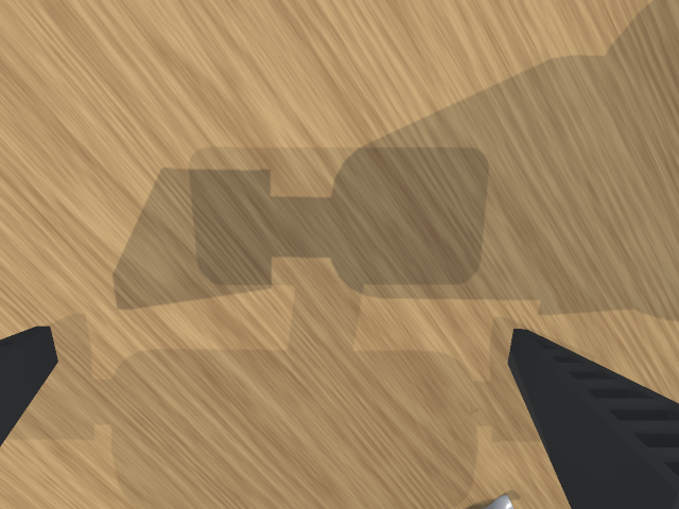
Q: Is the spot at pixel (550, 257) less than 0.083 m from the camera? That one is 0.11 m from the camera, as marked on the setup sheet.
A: Nope
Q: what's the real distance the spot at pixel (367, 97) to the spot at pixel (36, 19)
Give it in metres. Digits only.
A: 0.065
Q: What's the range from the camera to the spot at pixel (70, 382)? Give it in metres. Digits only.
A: 0.12
